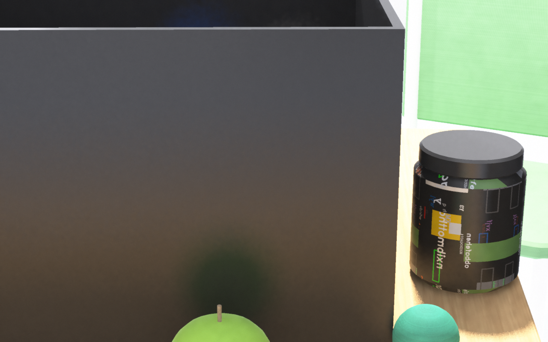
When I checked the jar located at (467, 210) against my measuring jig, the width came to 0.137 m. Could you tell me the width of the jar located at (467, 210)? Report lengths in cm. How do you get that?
Actual span = 13.7 cm (given)
No estimate is needed, so the answer is 13.7 cm.
